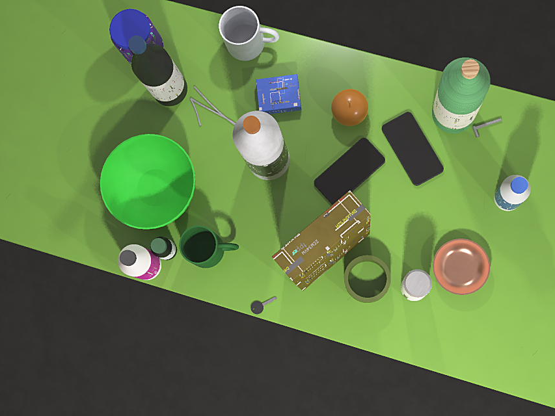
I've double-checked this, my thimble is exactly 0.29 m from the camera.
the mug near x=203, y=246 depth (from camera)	1.93 m
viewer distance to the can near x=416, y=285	1.75 m
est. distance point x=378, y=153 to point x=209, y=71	0.4 m
